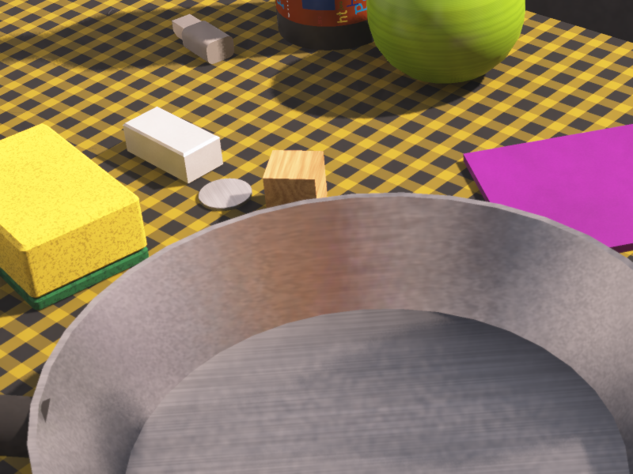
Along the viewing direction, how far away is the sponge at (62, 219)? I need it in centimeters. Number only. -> 63
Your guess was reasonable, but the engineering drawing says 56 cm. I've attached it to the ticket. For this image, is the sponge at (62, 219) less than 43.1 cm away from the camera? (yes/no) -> No.
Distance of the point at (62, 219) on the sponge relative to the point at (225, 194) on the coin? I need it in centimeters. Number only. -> 8.4
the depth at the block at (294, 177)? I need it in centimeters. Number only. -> 58.9
